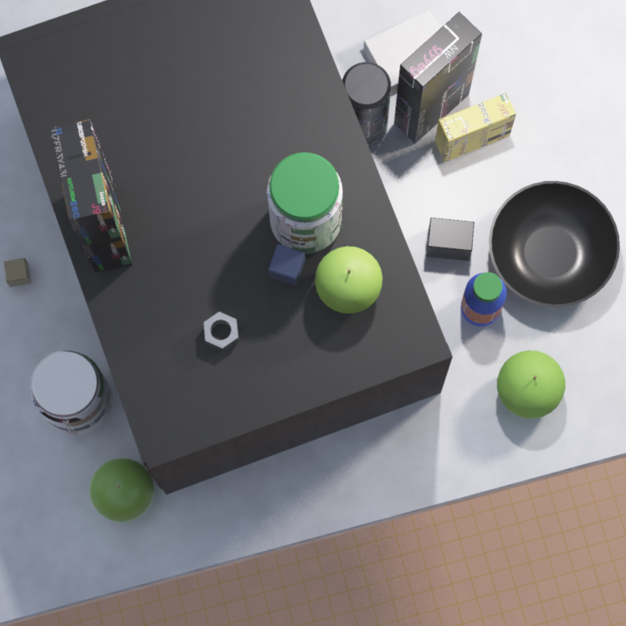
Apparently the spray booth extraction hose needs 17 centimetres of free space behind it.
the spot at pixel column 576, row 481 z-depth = 271 centimetres
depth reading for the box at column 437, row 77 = 187 centimetres
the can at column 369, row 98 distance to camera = 191 centimetres
